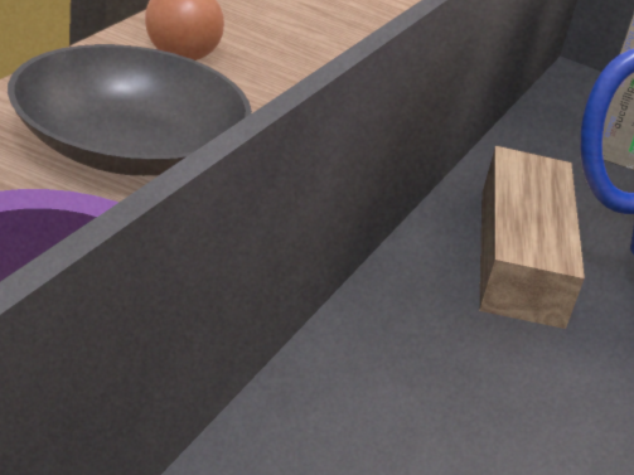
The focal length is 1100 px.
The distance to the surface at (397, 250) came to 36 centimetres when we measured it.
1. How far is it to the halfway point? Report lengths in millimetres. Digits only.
180
